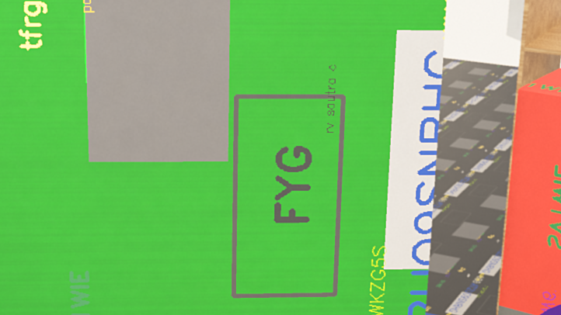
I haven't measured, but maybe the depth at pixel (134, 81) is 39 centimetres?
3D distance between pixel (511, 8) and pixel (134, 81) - 528 centimetres
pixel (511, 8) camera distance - 543 centimetres
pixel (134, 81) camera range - 30 centimetres
